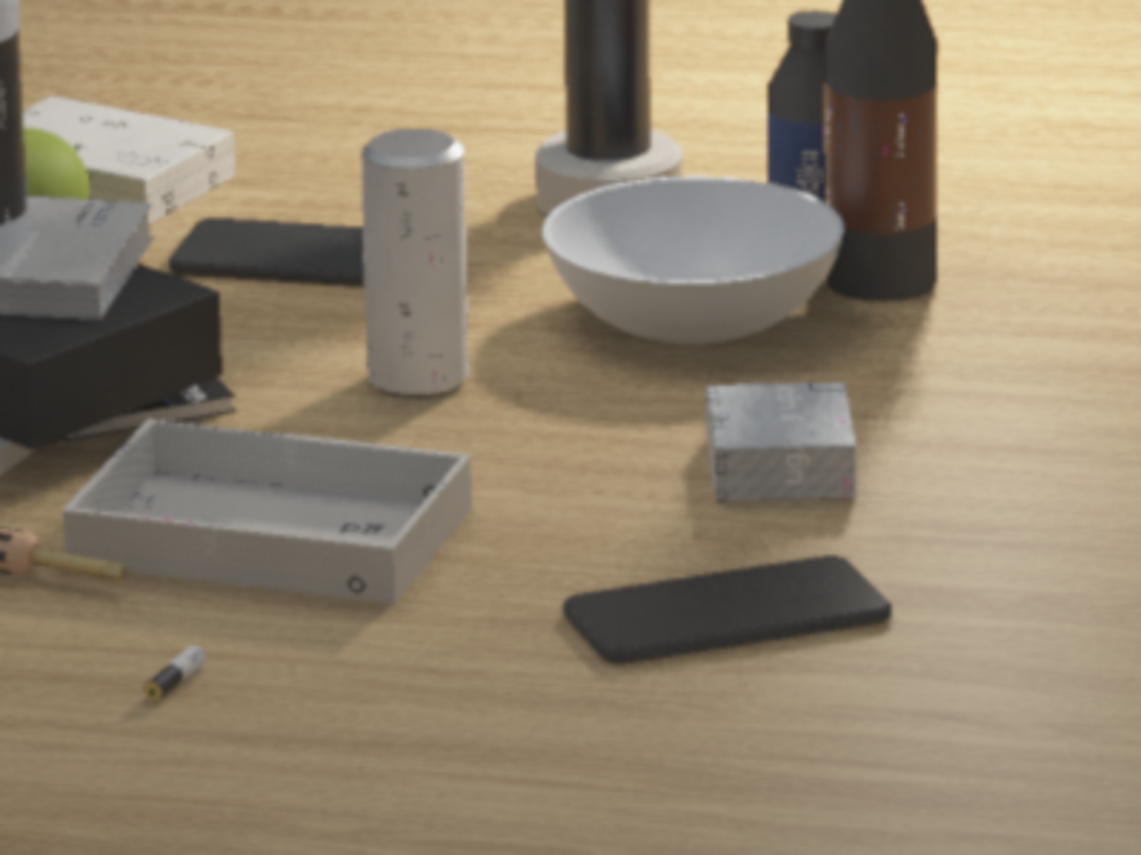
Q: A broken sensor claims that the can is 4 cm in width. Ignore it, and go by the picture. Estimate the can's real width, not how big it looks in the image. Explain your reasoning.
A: Distance ≈ 343.0 cm
Opposite edges: (364, 265), (464, 262)
Size in the image = √((464 - 364)² + (265 - 262)²) = 100 px
Focal length ≈ 6630 px
Real size = distance · size in the image / focal length = 343.0 · 100 / 6630 = 5.2 cm
